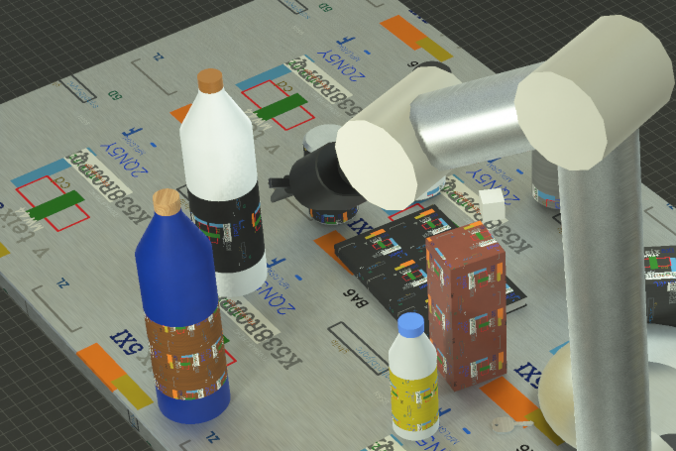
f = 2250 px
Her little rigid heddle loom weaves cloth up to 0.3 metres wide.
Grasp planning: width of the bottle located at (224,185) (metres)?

0.09 metres or so.

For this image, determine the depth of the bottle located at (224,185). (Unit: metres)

The depth is 2.75 metres.

